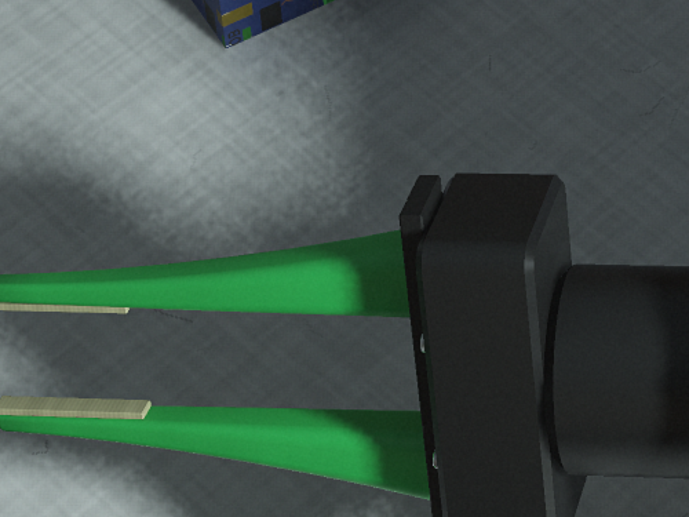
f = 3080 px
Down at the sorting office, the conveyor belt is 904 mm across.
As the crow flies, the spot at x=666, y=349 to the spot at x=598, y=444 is 30 mm.
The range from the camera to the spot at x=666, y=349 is 751 mm.
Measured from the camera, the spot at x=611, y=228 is 944 mm away.
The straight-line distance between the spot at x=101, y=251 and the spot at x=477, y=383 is 218 mm.
